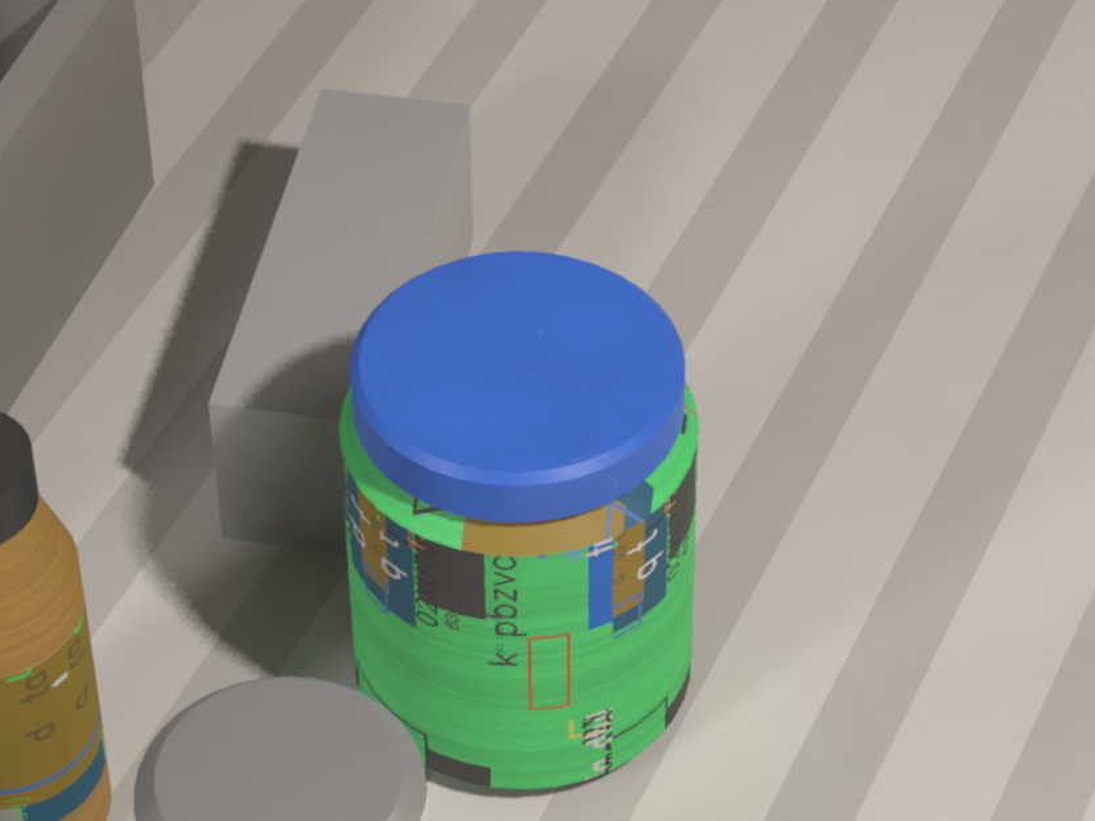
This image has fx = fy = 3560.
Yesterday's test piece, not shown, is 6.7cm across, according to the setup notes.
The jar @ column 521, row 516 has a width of 7.6cm.
